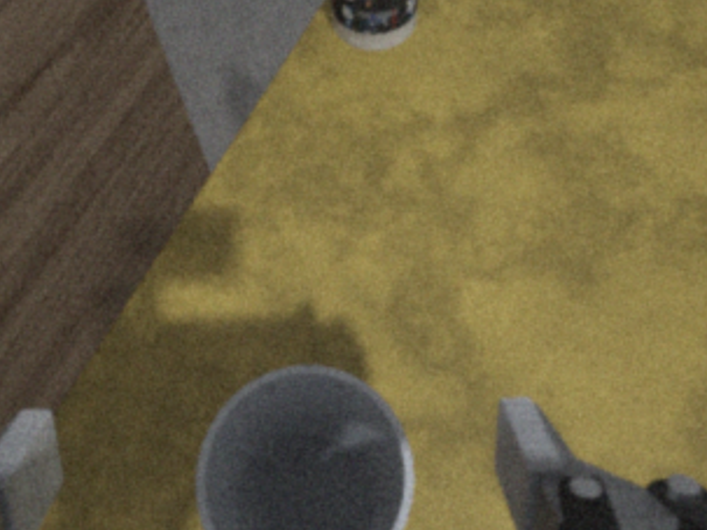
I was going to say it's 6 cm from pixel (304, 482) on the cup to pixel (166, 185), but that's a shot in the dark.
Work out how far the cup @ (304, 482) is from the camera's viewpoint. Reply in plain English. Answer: It's about 33 cm away.
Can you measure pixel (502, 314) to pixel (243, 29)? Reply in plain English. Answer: Close to 154 cm.
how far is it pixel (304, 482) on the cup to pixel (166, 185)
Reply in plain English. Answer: I get 82 cm.
